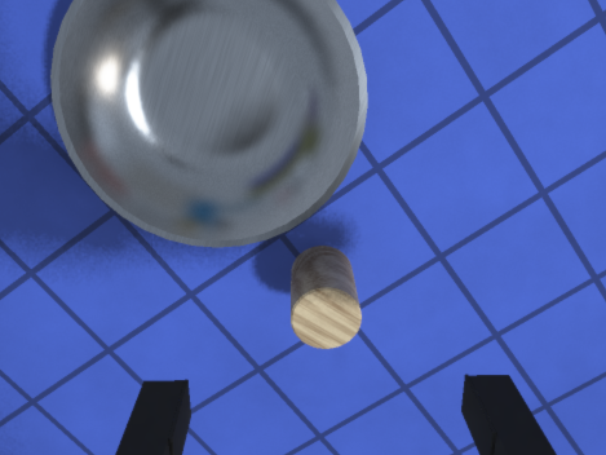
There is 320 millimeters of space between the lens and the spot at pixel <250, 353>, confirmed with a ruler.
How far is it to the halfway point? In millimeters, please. 160 millimeters
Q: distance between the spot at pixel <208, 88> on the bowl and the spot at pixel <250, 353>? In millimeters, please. about 148 millimeters
